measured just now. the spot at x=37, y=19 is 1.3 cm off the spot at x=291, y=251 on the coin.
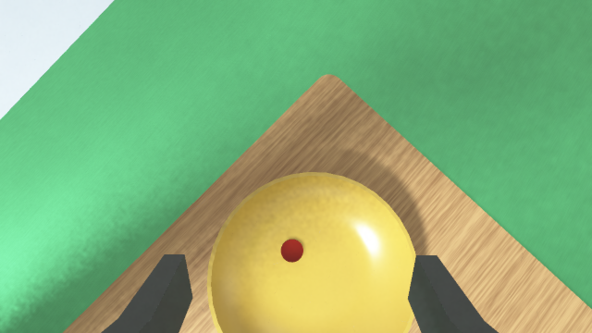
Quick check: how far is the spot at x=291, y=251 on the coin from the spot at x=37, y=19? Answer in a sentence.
Roughly 1.295 m. The 1.3 cm figure must have the wrong number or unit.
